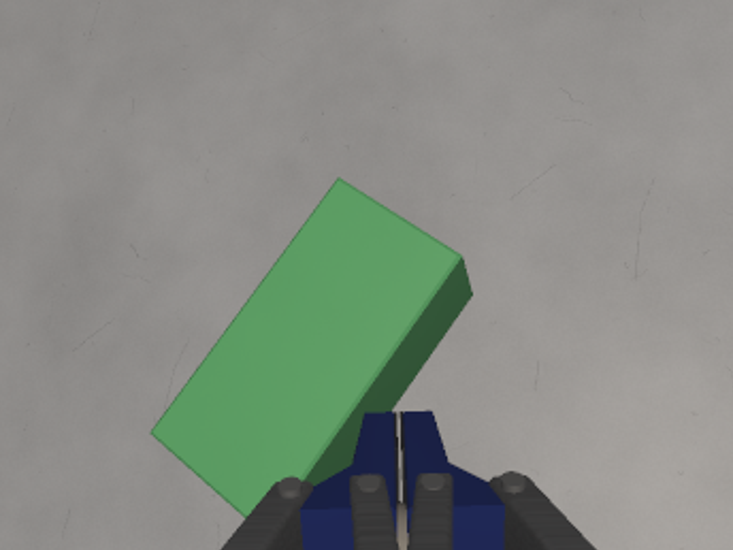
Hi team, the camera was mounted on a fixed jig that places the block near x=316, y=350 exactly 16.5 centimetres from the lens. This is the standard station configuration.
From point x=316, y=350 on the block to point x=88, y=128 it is 14.8 centimetres.
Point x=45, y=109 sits 26 centimetres from the camera.
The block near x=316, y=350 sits 16.5 centimetres from the camera.
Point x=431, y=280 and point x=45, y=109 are 18.3 centimetres apart.
